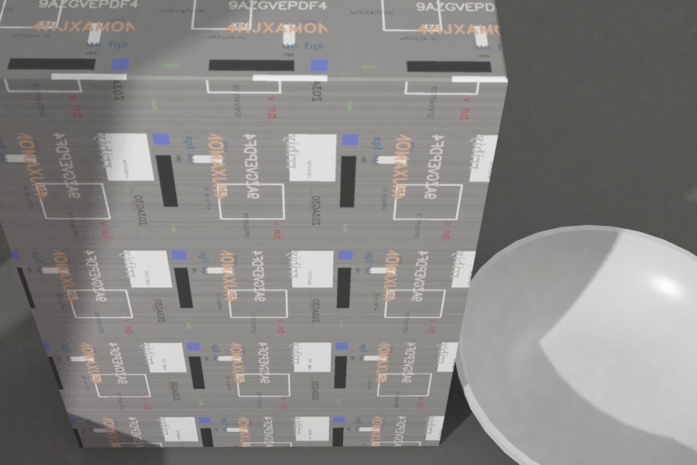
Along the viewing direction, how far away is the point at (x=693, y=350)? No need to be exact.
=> 20 inches.
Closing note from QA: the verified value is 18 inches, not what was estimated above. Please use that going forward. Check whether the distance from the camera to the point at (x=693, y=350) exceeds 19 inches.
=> No.
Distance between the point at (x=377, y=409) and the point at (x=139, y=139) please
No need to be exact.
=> 6 inches.
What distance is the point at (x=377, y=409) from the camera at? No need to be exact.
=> 16 inches.
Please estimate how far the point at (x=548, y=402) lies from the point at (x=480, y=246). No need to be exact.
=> 3 inches.
